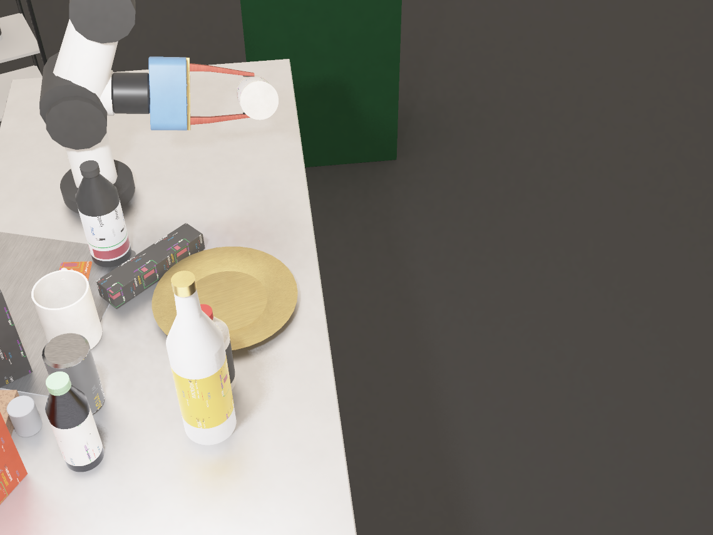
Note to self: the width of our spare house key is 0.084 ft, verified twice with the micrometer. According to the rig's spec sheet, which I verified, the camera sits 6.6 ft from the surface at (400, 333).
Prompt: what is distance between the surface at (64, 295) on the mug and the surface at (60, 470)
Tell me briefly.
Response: Straight line: 0.7 ft.

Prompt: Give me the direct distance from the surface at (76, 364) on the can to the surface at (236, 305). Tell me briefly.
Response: 0.8 ft

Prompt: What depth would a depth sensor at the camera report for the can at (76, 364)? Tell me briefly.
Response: 3.2 ft.

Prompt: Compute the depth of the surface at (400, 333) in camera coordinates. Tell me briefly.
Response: No need to estimate: it's 6.6 ft.

